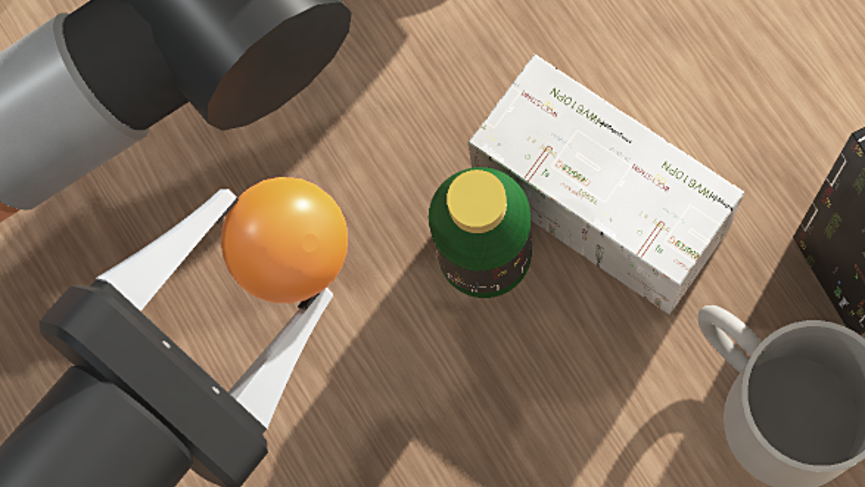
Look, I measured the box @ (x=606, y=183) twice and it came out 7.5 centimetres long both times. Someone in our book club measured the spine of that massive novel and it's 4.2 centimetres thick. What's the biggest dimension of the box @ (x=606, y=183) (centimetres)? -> 7.5 centimetres
